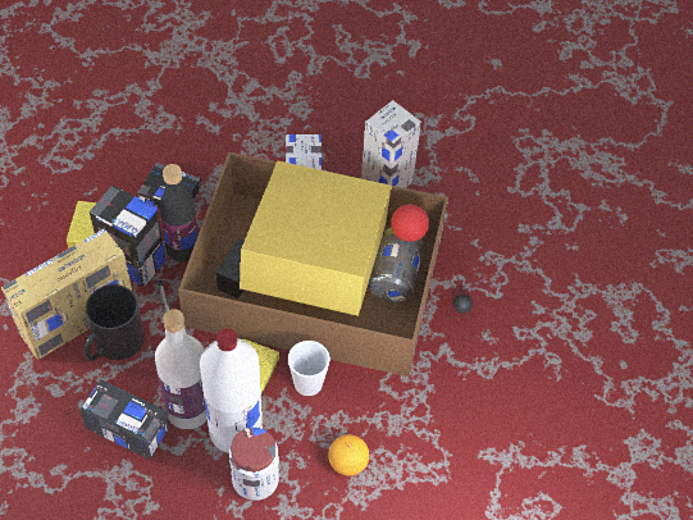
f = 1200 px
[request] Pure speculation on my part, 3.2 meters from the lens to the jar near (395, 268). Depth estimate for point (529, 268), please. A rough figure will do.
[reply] 2.2 meters
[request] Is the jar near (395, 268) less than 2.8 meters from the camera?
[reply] yes
